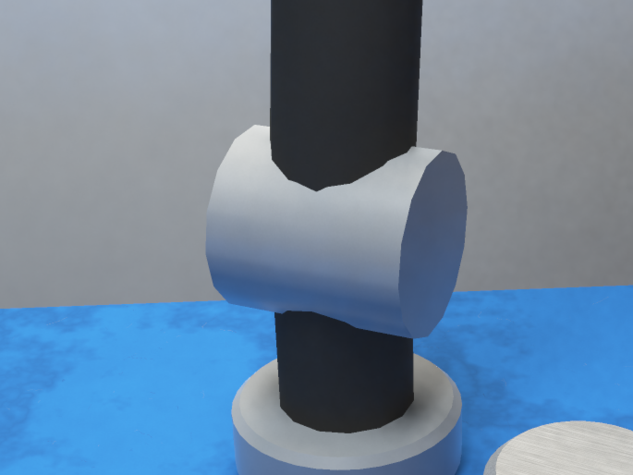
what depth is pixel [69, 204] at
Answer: about 1087 millimeters
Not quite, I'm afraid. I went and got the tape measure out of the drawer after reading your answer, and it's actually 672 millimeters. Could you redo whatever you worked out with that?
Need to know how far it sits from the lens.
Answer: 672 millimeters
